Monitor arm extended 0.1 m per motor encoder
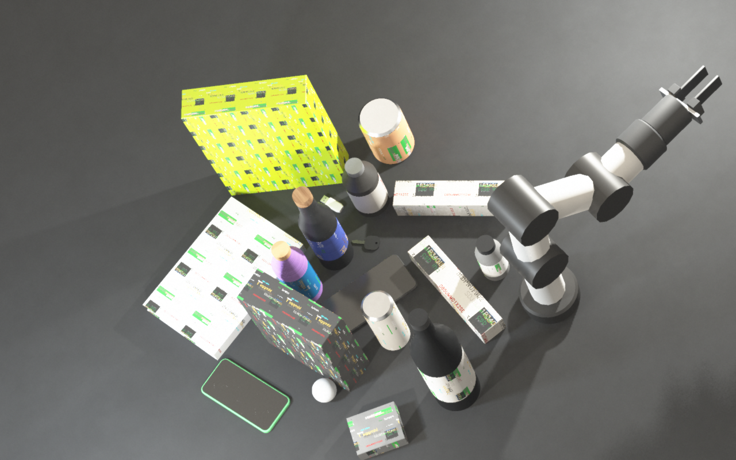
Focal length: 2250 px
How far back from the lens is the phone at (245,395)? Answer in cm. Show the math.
Actual size ≈ 7.1 cm
Edges: (234, 413), (257, 377)
Apparent size = sqrt((257 - 234)^2 + (413 - 377)^2) = 43 px
Depth = focal length * actual size / apparent size = 2250 * 7.1 / 43 = 371.5 cm
